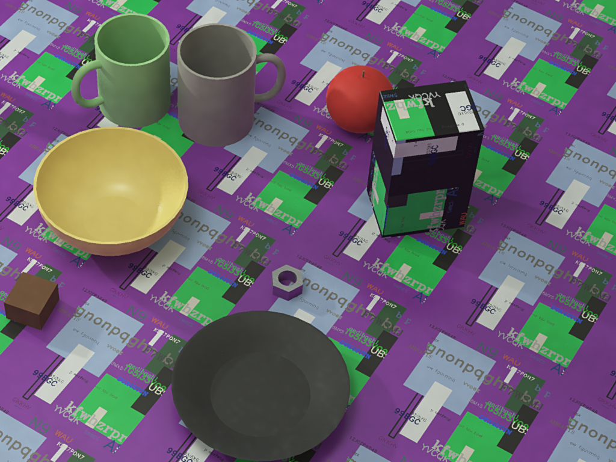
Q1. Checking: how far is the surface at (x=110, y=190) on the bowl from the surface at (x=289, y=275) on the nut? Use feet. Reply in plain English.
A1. Straight-line distance, the surface at (x=110, y=190) on the bowl to the surface at (x=289, y=275) on the nut: 0.8 ft.

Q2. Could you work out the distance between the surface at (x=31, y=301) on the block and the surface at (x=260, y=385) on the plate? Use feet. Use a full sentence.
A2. A string stretched from the surface at (x=31, y=301) on the block to the surface at (x=260, y=385) on the plate would measure 0.8 ft.

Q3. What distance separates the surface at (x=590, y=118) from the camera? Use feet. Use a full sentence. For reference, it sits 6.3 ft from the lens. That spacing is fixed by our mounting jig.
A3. The camera sees the surface at (x=590, y=118) at a depth of 6.3 ft.

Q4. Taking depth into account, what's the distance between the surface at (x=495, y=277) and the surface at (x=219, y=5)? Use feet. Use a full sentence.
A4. The Euclidean distance from the surface at (x=495, y=277) to the surface at (x=219, y=5) measures 1.7 ft.

